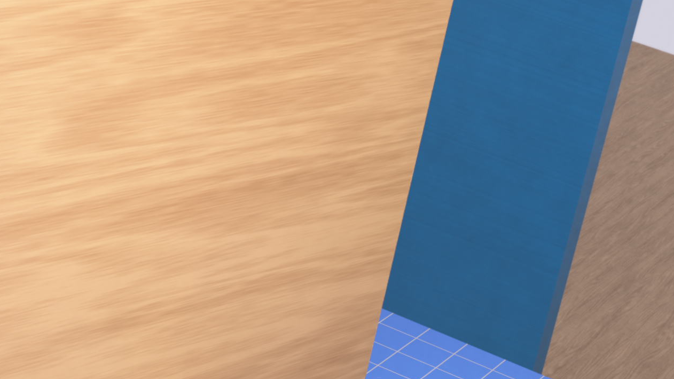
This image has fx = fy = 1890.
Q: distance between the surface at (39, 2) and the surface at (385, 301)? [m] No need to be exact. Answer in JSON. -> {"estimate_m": 1.8}
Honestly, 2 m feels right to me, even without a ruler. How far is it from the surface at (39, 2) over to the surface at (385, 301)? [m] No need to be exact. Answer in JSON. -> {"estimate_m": 1.8}
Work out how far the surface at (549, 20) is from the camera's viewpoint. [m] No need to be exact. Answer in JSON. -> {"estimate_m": 2.7}
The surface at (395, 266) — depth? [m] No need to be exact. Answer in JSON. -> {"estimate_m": 3}
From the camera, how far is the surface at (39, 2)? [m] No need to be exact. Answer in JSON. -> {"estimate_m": 1.3}
